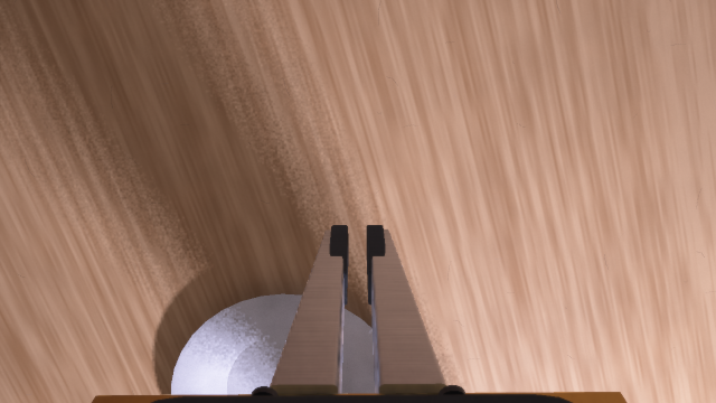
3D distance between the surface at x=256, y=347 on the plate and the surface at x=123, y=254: 10.7 centimetres
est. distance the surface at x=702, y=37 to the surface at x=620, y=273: 15.5 centimetres
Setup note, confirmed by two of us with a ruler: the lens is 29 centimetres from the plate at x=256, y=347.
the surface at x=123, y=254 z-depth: 27.8 centimetres
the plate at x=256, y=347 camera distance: 29 centimetres
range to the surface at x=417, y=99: 26.2 centimetres
